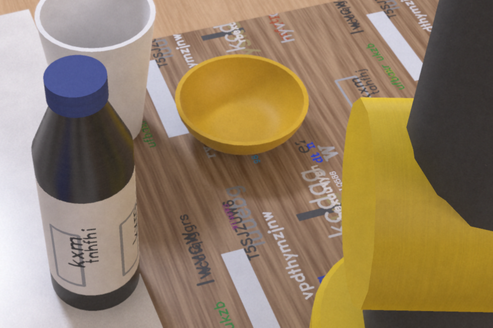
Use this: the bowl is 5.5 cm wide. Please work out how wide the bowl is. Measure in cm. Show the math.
Real size ~ 5.5 cm (from the question)
No estimate is needed, so the answer is 5.5 cm.
